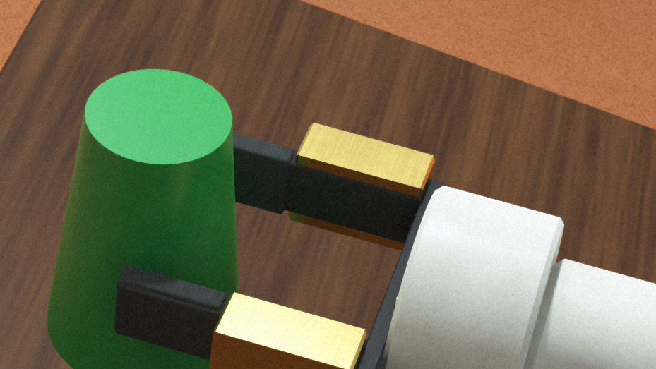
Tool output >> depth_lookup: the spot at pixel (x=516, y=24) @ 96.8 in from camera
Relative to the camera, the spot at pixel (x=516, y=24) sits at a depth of 96.8 in.
